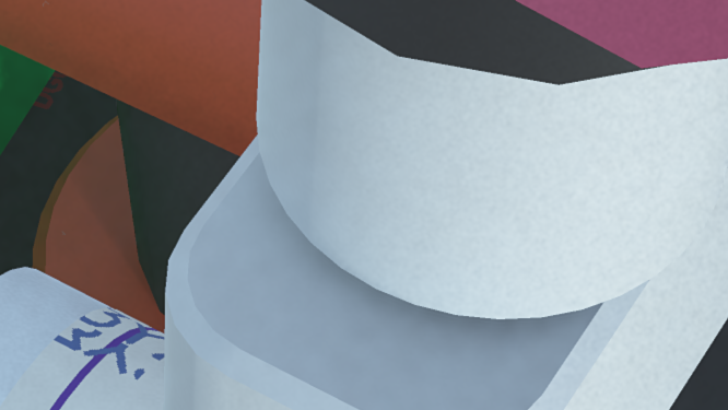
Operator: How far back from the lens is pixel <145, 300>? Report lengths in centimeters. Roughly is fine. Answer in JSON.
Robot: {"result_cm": 96}
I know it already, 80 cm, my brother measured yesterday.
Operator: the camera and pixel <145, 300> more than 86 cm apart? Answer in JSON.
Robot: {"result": false}
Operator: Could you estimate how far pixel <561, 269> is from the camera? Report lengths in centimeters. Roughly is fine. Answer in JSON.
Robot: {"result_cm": 35}
